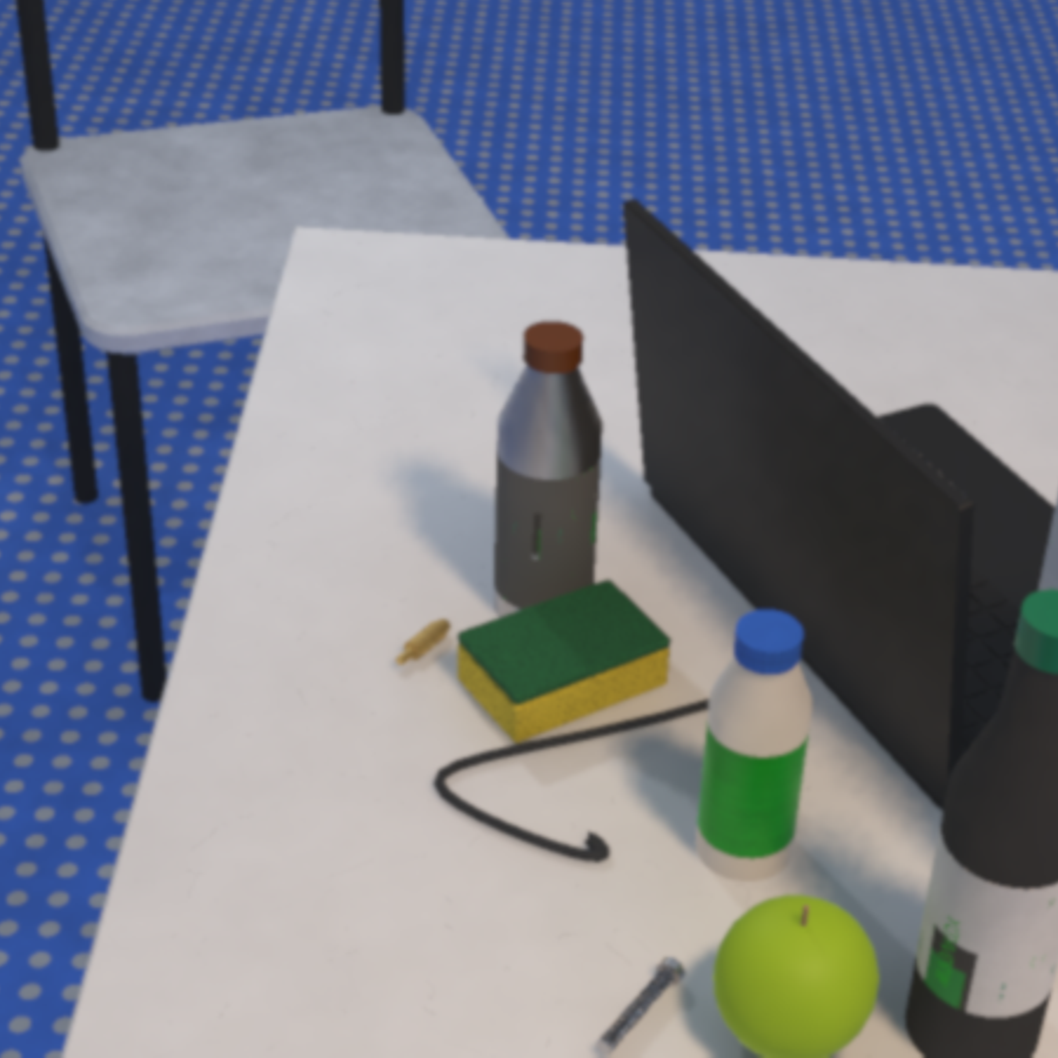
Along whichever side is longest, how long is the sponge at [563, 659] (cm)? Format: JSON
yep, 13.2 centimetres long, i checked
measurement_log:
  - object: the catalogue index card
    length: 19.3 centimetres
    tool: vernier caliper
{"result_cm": 13.2}
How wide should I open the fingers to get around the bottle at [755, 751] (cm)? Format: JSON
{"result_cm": 6.1}
